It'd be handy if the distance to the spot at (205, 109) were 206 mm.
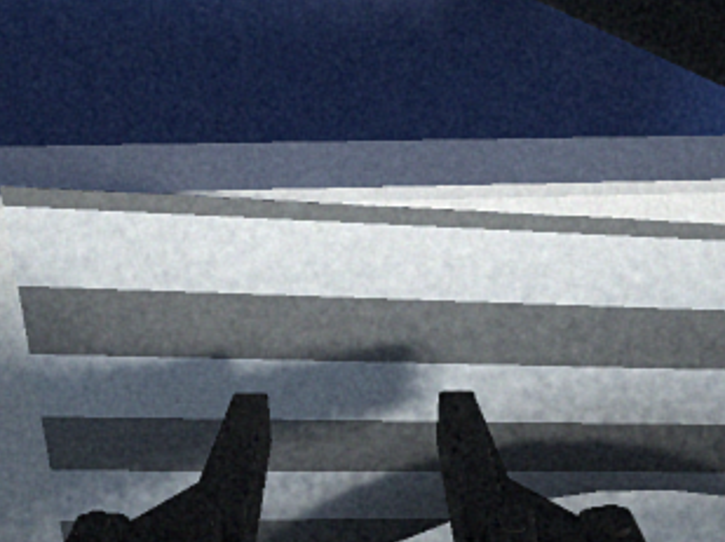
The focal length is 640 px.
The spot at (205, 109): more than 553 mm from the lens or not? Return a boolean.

True

